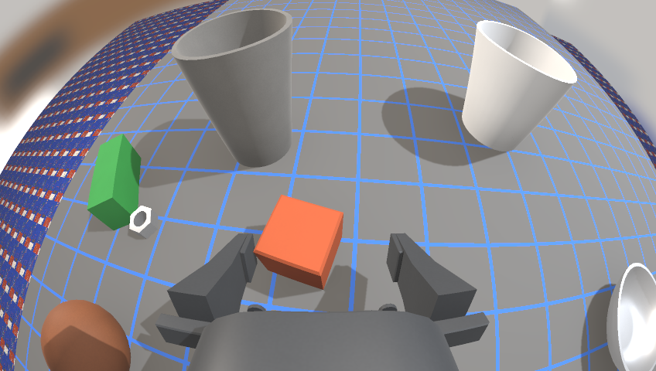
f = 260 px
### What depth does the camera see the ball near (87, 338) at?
Looks like 72 mm.

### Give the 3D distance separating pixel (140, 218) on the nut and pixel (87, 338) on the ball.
Somewhere around 98 mm.

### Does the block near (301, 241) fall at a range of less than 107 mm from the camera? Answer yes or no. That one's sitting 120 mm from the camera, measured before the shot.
no

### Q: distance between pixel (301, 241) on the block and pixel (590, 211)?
I get 258 mm.

